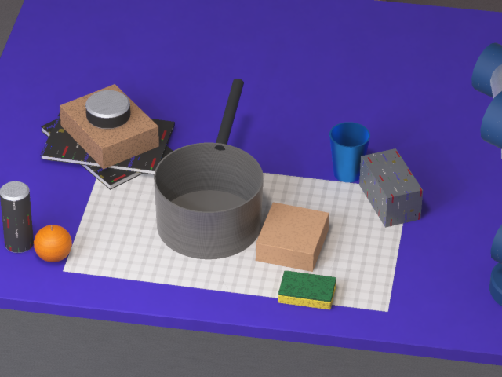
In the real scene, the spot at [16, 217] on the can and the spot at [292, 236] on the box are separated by 0.5 metres, point to point.
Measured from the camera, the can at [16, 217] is 3.53 metres away.
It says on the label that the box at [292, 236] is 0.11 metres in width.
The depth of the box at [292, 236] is 3.42 metres.
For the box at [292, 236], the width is 0.11 metres.
